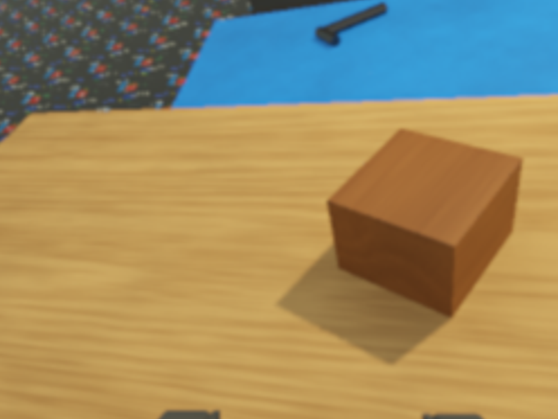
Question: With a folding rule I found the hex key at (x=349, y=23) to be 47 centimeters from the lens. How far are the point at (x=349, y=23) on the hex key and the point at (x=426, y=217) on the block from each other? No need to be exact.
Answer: 30 centimeters.

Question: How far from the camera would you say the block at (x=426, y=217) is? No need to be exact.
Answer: 21 centimeters.

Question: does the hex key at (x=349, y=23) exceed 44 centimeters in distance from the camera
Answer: Yes.

